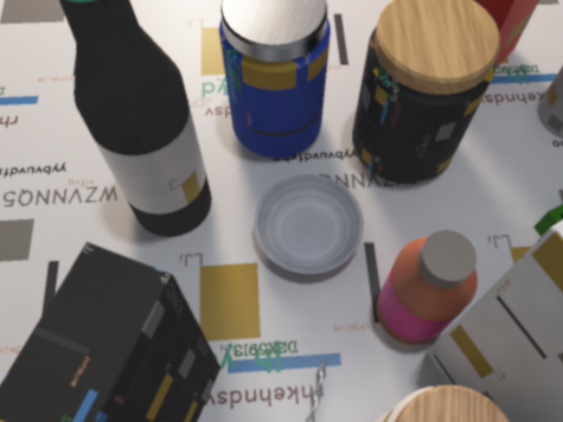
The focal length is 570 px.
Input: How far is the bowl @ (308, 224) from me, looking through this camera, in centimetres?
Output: 43
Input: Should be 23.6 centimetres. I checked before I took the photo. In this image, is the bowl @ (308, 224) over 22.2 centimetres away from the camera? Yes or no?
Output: Yes
